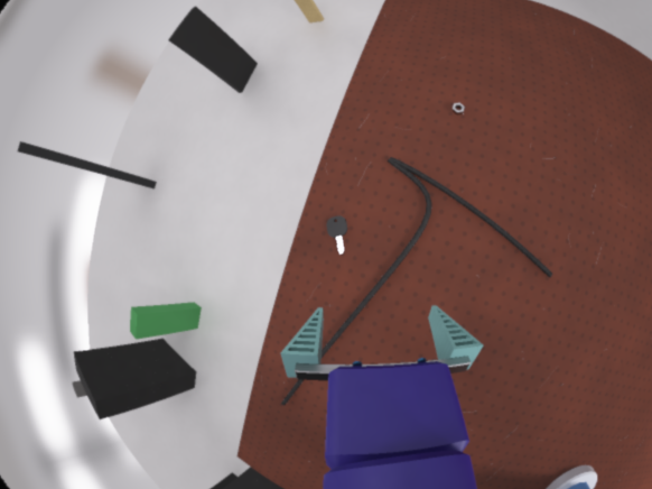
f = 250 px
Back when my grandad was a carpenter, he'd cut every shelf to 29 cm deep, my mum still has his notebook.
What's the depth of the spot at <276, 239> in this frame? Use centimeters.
About 135 cm from the camera.
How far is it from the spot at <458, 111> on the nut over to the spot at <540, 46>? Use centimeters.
Around 21 cm, point to point.
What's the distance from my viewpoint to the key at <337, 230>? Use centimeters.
28 cm, roughly.
